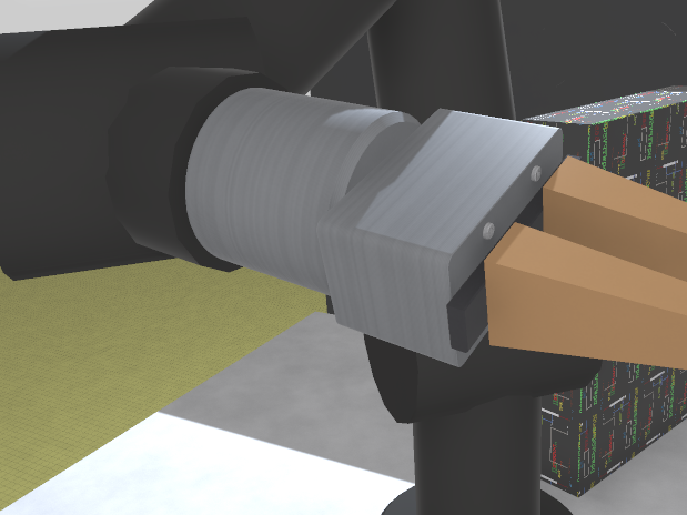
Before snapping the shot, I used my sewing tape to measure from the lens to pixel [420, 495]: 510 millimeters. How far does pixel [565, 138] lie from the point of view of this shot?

540 millimeters

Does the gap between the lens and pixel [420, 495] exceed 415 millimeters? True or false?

true

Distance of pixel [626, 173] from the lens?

564 millimeters

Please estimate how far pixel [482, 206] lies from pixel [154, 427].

597 millimeters

